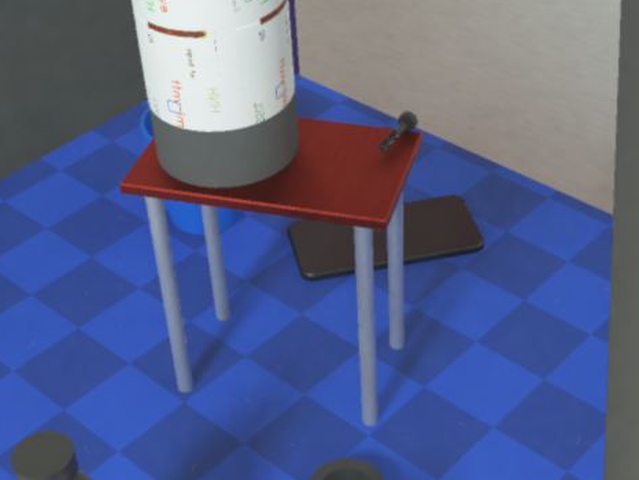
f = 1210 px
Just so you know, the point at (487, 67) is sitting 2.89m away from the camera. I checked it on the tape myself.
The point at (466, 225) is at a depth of 0.95m.
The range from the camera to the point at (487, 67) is 2.89m.
